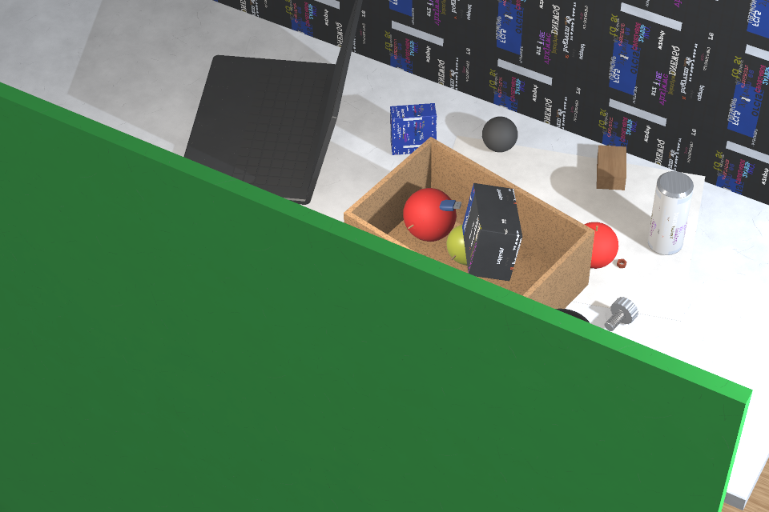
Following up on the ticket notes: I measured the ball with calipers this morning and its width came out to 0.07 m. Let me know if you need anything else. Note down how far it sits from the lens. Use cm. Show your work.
Real span = 7.0 cm (given)
Endpoints: (482, 134), (517, 134)
Span in the image = 517 − 482 = 35 px
Focal length ≈ 1640 px
Depth = focal length × real span ÷ span in the image = 1640 × 7.0 ÷ 35 = 328.0 cm
